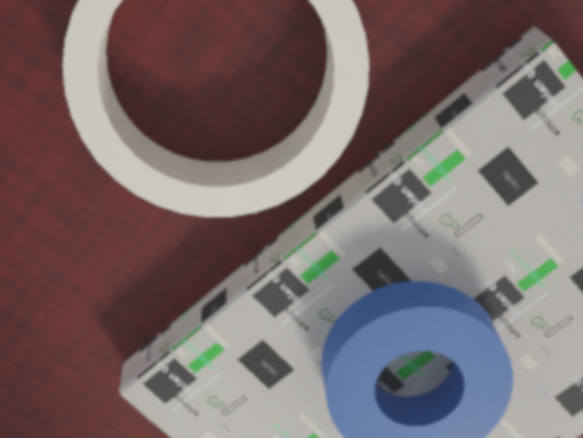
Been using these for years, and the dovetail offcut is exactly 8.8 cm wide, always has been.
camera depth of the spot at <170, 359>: 35.4 cm
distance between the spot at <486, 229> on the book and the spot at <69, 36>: 15.6 cm
